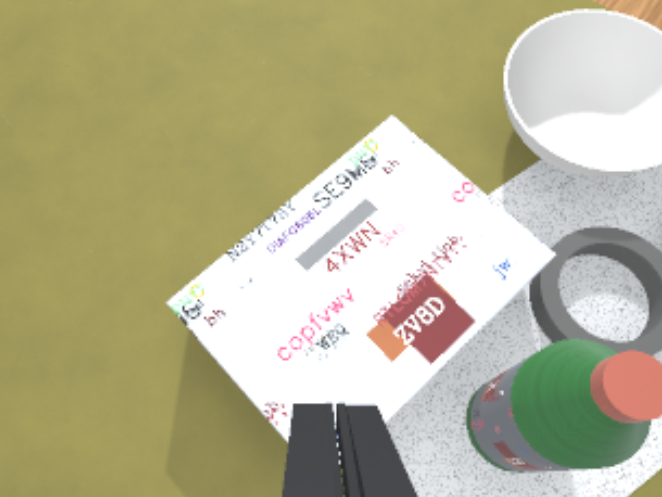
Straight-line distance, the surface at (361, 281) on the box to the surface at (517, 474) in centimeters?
17.6
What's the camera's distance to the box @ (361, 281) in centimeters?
38.6
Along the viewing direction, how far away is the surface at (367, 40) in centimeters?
55.1
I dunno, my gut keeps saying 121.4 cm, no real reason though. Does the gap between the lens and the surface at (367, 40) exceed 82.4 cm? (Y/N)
N.
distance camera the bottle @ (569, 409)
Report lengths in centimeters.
28.2
